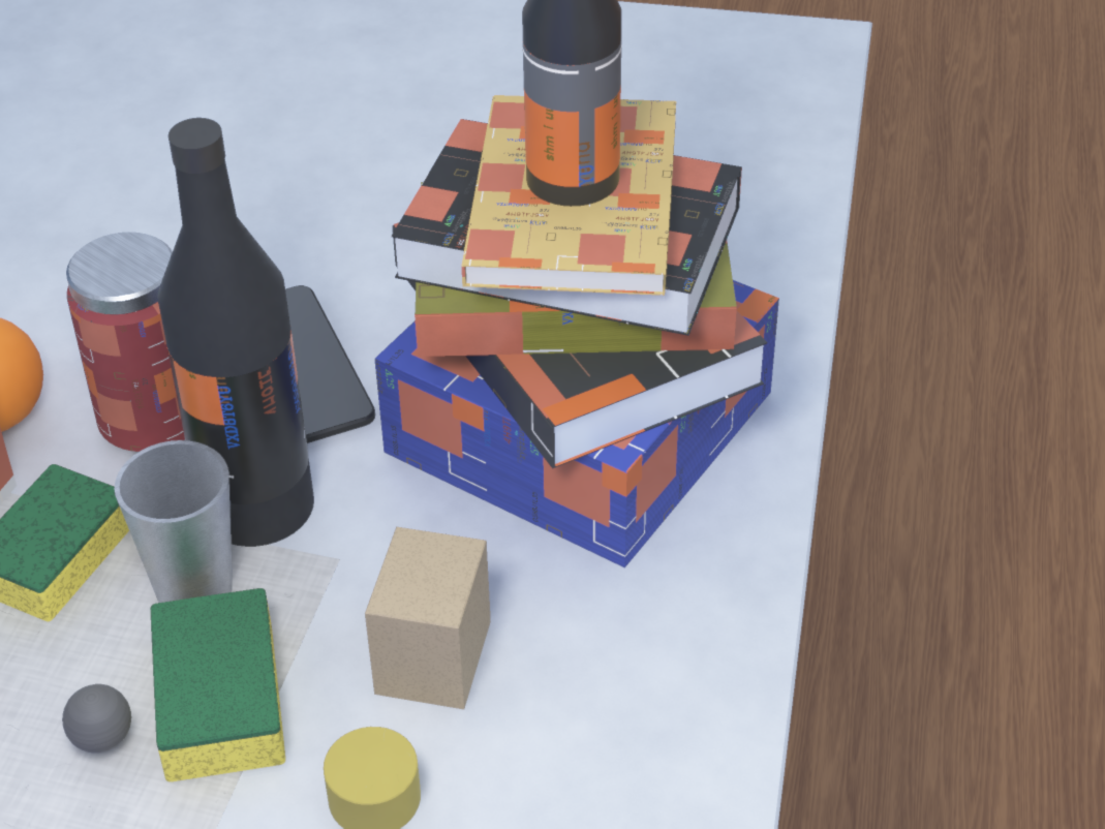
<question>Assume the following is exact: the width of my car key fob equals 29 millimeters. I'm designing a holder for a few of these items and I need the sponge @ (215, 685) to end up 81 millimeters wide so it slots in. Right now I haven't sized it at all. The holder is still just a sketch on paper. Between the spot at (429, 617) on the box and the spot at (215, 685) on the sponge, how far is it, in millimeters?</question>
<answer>133 millimeters.</answer>
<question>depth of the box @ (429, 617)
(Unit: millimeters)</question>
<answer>1102 millimeters.</answer>
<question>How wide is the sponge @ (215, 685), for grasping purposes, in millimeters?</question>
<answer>71 millimeters.</answer>
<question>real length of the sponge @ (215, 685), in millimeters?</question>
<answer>112 millimeters.</answer>
